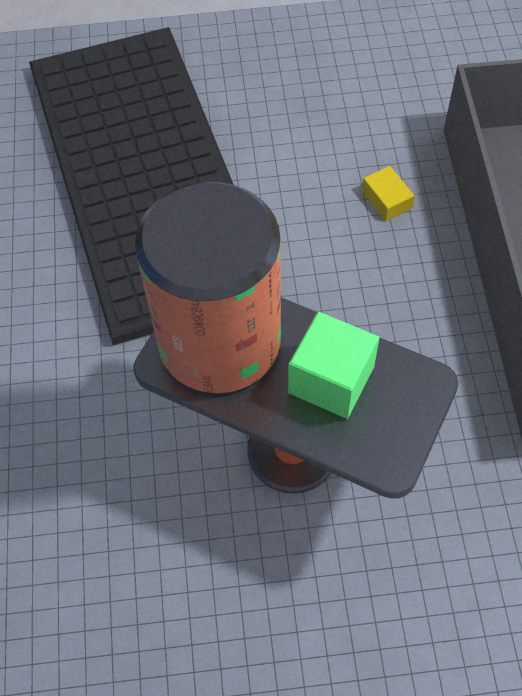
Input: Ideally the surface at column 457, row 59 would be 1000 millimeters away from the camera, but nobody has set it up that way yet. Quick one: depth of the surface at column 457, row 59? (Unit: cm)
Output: 84.8
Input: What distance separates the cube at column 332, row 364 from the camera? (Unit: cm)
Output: 52.1
